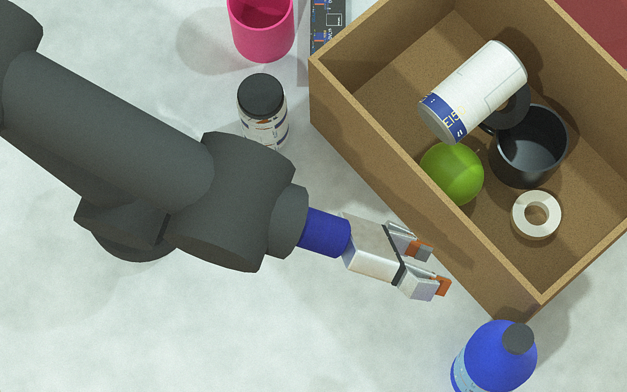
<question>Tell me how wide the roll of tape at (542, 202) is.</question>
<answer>0.06 metres.</answer>
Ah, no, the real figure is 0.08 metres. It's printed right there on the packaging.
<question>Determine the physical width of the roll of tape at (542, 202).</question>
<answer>0.08 metres.</answer>
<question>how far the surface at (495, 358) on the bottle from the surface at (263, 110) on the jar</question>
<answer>0.55 metres.</answer>
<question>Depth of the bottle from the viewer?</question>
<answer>1.64 metres.</answer>
